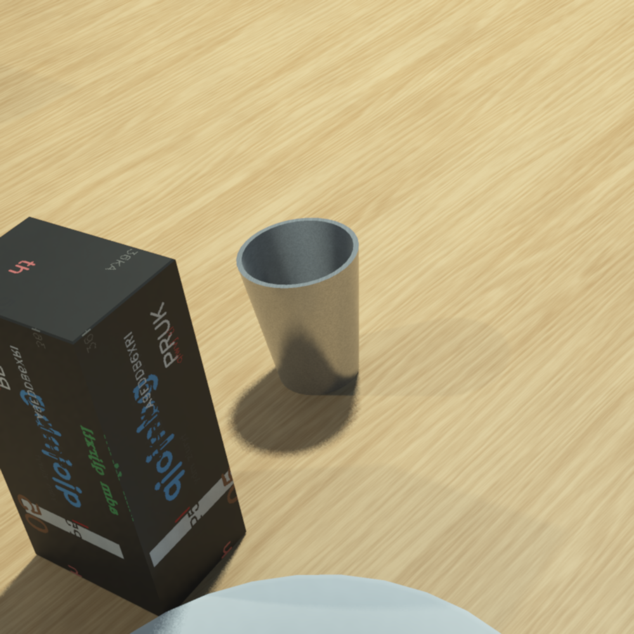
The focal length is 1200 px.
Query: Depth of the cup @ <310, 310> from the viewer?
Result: Approx. 654 millimeters
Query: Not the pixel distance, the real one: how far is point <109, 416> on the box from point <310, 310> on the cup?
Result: Approx. 173 millimeters
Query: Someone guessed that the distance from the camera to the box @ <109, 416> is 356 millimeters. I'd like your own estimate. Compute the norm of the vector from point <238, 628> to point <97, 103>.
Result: Approx. 625 millimeters
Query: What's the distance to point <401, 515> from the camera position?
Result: Approx. 614 millimeters
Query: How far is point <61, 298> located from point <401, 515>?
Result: Approx. 215 millimeters
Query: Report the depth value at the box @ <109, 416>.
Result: Approx. 509 millimeters
